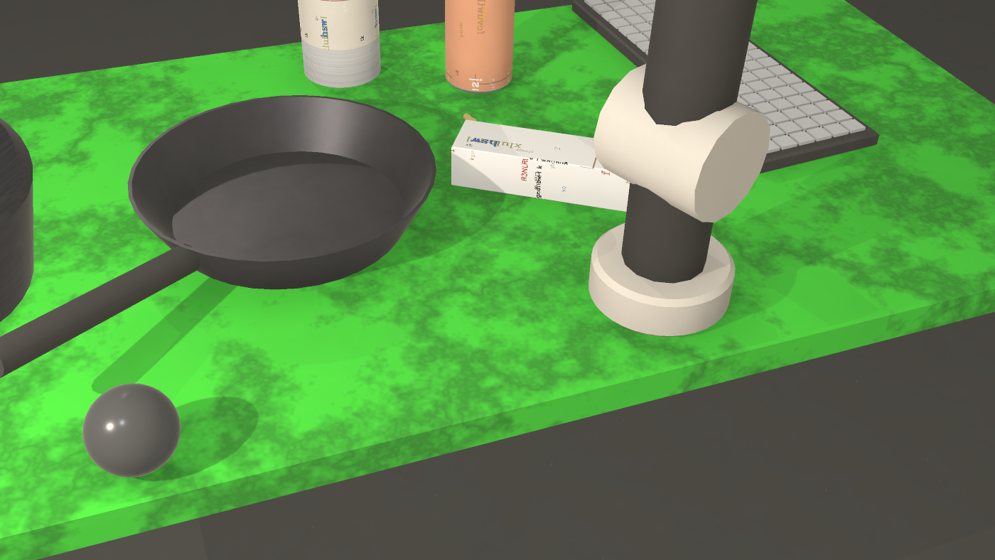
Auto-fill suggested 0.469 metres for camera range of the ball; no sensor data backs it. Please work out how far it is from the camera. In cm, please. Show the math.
Actual span ≈ 5.5 cm
Endpoints: (97, 464), (165, 396)
Span in pixels = √((165 - 97)² + (464 - 396)²) = 96 px
Focal length ≈ 1100 px
Distance = focal length × actual span / span in pixels = 1100 × 5.5 / 96 = 63.0 cm
